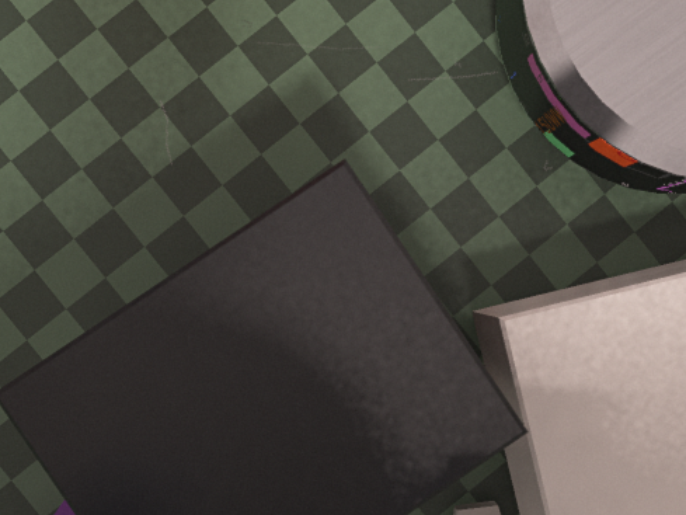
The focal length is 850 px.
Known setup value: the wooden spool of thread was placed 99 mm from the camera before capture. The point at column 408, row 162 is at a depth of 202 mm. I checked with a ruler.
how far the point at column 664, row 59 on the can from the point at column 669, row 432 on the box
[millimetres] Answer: Roughly 74 mm.
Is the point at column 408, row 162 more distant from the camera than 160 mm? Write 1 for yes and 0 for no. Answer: 1
